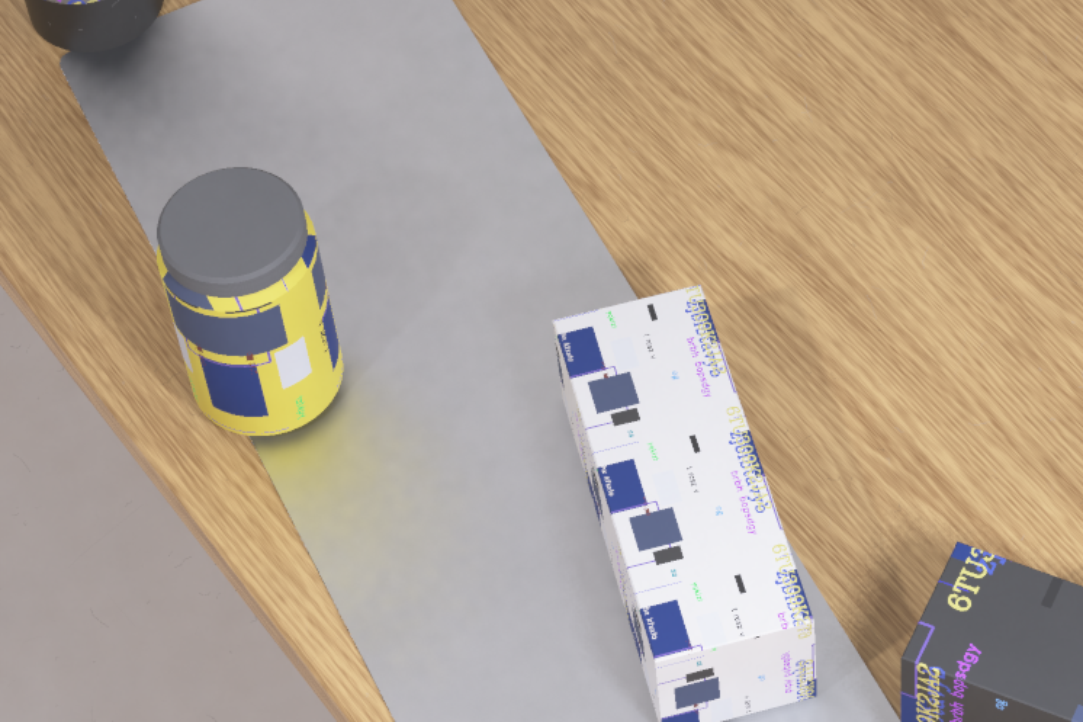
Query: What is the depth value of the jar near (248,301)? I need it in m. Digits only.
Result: 1.62
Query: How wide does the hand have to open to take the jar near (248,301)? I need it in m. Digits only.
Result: 0.08
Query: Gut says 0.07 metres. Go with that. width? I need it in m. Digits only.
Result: 0.08
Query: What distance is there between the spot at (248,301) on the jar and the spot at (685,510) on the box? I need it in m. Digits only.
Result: 0.23
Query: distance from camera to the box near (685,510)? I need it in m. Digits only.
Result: 1.59
